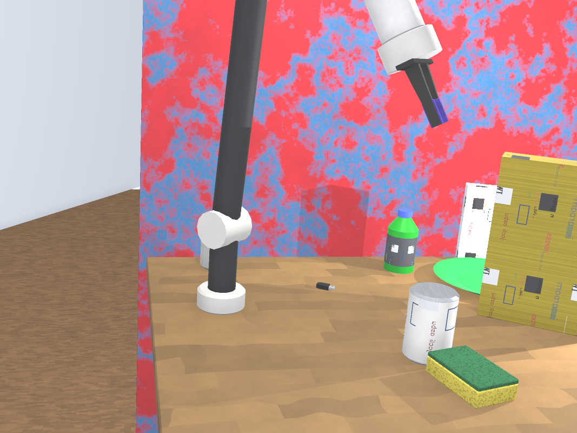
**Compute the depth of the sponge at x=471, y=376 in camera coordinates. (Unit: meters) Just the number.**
0.963

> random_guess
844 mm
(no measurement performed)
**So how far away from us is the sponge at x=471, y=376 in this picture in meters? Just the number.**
0.963

